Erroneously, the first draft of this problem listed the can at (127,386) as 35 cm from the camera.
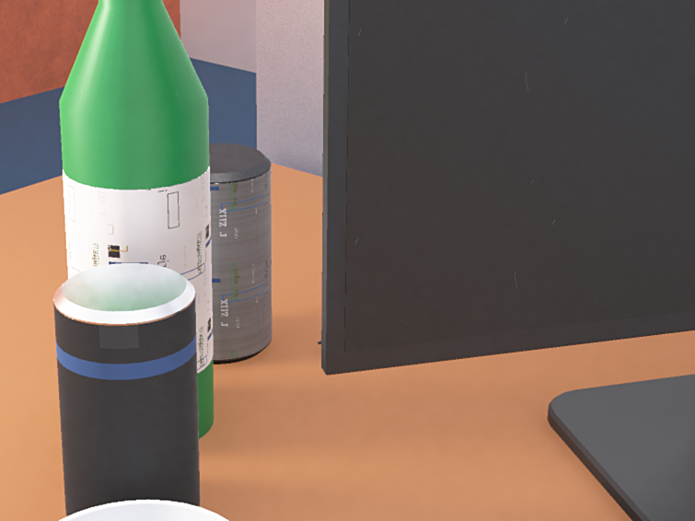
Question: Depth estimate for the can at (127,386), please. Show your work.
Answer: Physical size ≈ 6.4 cm
Edges: (59, 391), (197, 383)
Apparent size = √((197 − 59)² + (391 − 383)²) = 138 px
Focal length ≈ 1480 px
Distance = focal length × physical size ÷ apparent size = 1480 × 6.4 ÷ 138 = 68.6 cm
